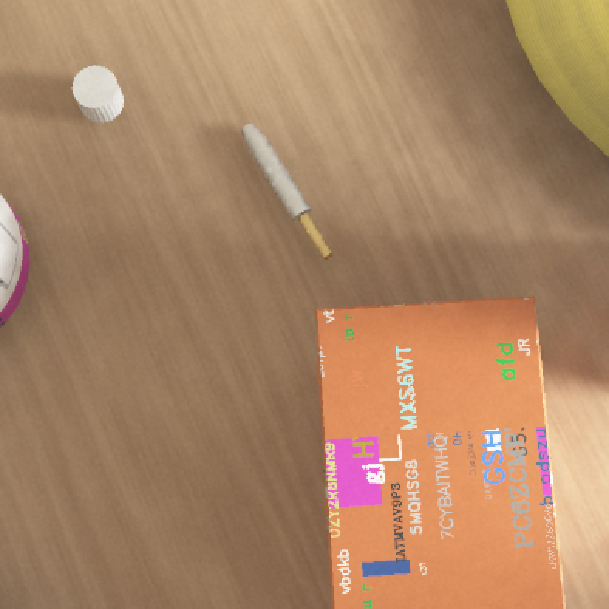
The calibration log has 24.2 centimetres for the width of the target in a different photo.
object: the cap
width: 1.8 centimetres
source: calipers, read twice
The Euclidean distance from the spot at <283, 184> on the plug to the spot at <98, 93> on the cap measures 8.6 centimetres.
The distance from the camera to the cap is 58.5 centimetres.
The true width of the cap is 1.8 centimetres.
